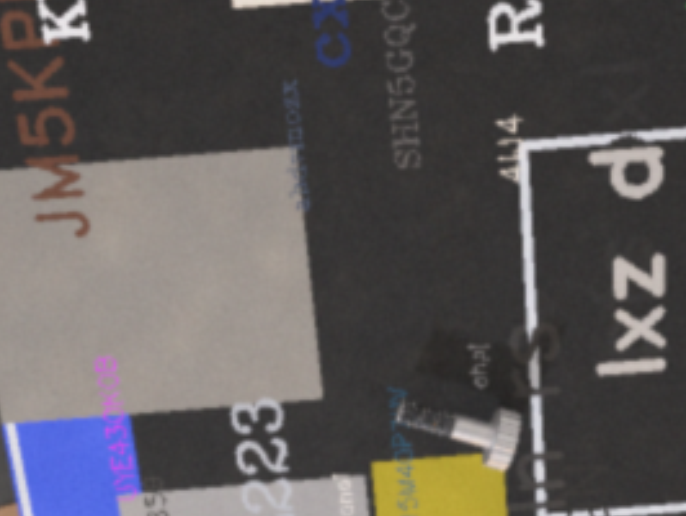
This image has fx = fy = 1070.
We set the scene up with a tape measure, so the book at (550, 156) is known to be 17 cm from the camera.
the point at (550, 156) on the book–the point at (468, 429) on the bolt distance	5 cm.
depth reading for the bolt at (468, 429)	17 cm.
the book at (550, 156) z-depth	17 cm.
